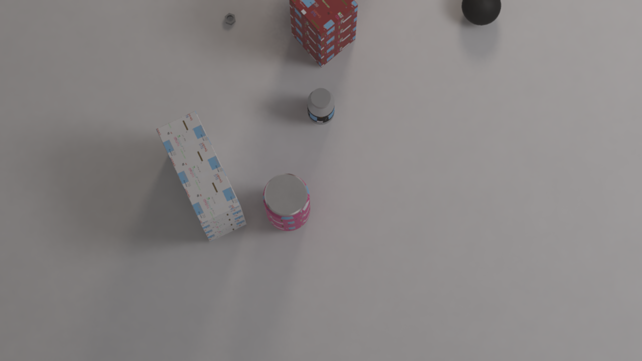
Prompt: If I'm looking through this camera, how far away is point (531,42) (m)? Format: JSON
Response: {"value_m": 2.56}

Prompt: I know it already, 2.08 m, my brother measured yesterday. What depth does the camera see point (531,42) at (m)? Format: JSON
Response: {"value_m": 2.08}

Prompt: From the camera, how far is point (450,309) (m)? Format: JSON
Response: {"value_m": 2.02}

